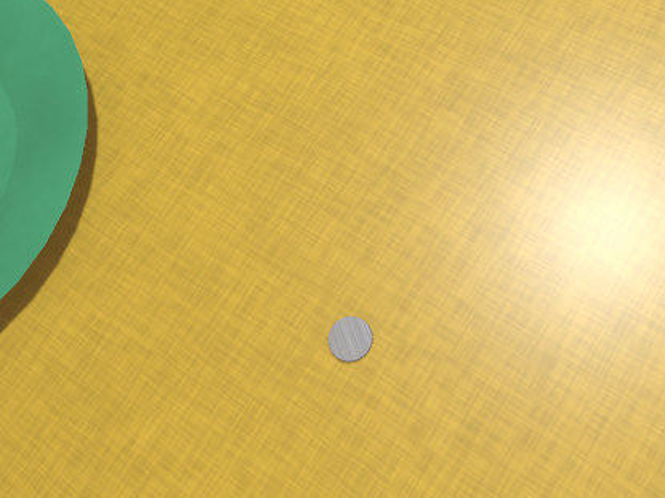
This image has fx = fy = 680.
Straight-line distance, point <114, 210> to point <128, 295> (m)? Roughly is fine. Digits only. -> 0.05
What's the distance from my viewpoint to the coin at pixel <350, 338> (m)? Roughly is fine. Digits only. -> 0.31
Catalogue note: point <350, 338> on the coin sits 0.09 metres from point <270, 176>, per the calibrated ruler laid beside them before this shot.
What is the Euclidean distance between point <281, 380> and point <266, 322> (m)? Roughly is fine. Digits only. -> 0.03
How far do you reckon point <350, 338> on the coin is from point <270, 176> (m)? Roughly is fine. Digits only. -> 0.09
